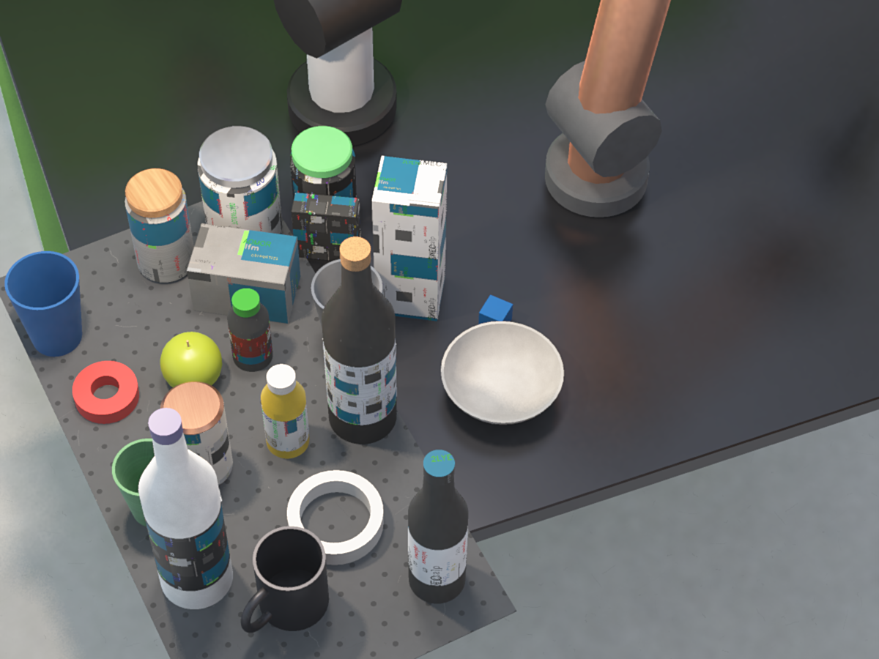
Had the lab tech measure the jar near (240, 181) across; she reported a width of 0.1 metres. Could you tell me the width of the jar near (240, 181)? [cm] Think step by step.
True size = 10.0 cm (given)
So the width is 10.0 cm.
